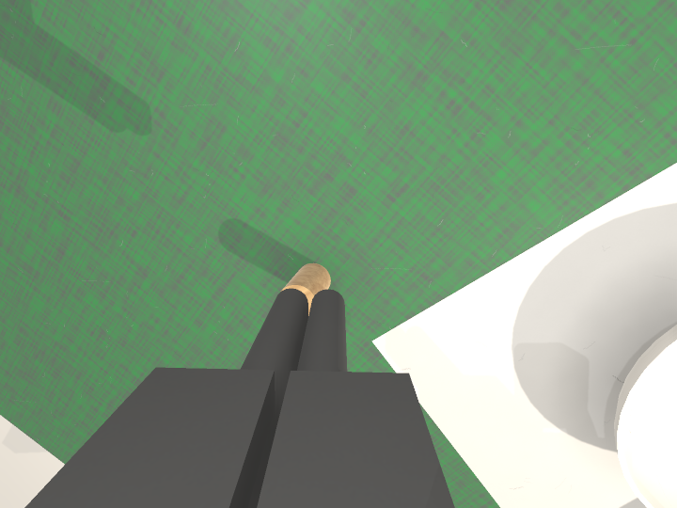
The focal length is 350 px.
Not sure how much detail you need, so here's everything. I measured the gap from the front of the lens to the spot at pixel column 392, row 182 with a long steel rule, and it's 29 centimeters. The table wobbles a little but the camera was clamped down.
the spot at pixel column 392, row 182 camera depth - 29 centimeters
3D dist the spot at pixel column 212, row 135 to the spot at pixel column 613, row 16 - 31 centimeters
